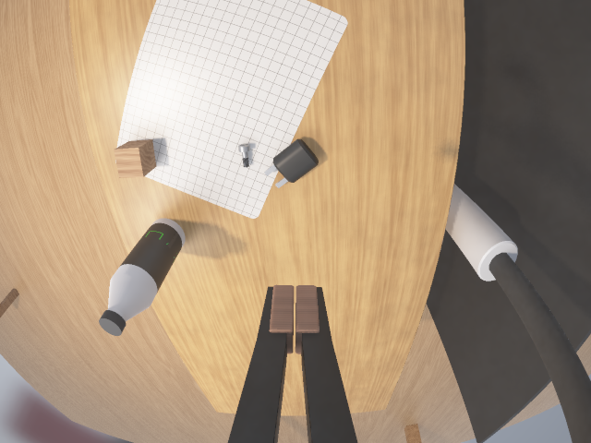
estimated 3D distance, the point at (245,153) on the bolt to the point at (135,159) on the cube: 6 inches.
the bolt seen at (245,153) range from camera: 14 inches.
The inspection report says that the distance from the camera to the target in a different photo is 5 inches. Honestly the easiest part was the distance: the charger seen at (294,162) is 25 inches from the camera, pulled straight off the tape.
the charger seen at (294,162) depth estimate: 25 inches.
